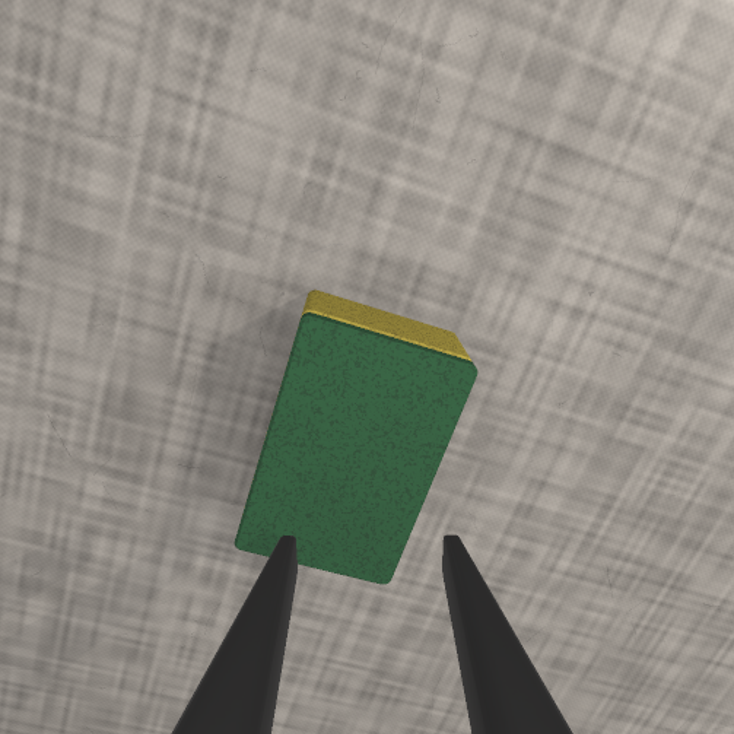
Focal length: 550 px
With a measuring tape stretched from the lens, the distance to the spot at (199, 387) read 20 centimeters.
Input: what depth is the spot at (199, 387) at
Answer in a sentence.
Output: The z-distance from the camera to the spot at (199, 387) is 20 centimeters.
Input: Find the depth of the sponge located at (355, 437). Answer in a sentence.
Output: The camera sees the sponge located at (355, 437) at a depth of 16.8 centimeters.
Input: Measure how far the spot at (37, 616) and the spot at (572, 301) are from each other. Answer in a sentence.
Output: As the crow flies, the spot at (37, 616) to the spot at (572, 301) is 25.1 centimeters.
